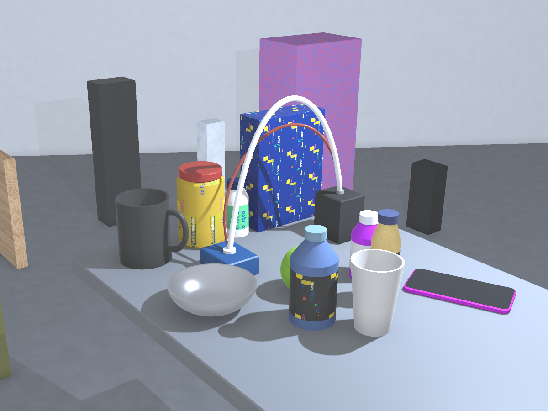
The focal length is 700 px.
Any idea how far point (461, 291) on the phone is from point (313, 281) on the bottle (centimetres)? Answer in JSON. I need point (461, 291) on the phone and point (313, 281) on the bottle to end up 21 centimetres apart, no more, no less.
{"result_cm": 26}

